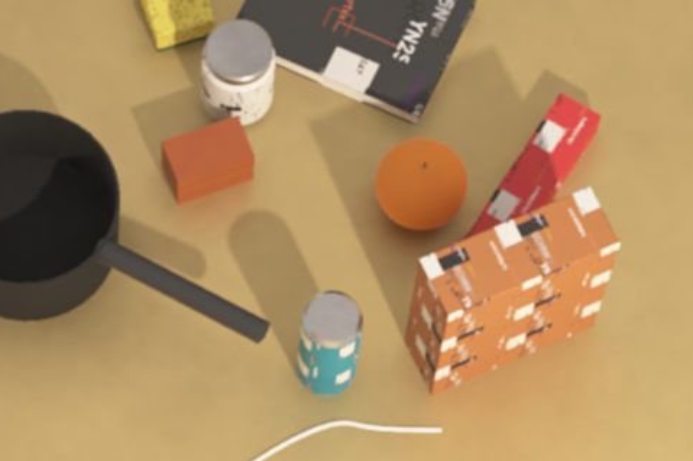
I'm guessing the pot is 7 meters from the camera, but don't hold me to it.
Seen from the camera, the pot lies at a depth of 3.26 meters.
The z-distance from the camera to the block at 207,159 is 3.23 meters.
